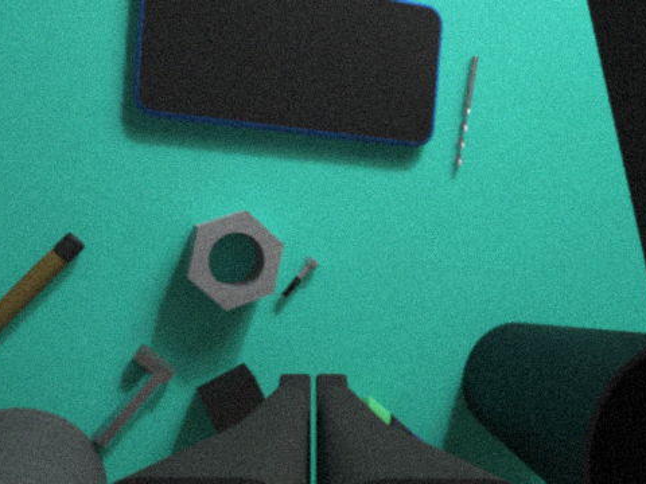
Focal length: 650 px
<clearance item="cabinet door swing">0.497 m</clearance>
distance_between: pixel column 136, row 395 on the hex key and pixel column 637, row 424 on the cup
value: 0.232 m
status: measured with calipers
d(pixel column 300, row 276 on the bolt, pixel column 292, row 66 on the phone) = 0.097 m
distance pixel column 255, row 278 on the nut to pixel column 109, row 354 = 0.073 m
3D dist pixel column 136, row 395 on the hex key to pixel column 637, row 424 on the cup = 0.232 m
